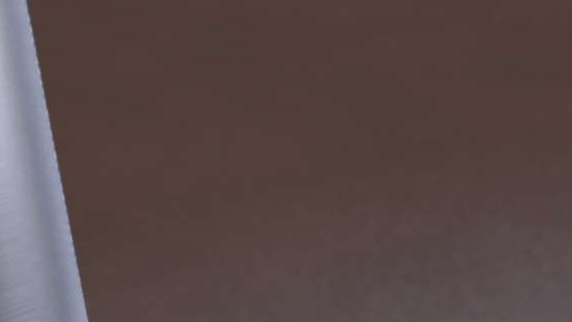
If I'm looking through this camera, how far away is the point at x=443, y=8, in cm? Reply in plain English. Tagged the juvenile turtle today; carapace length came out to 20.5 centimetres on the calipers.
In camera coordinates, the point at x=443, y=8 has a depth of 128 cm.
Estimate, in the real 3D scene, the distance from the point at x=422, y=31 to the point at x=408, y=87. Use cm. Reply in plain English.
In the real scene, the point at x=422, y=31 and the point at x=408, y=87 are separated by 6.8 cm, point to point.
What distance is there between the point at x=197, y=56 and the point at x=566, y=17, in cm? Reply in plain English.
Measured in 3D, the distance from the point at x=197, y=56 to the point at x=566, y=17 is 16.6 cm.
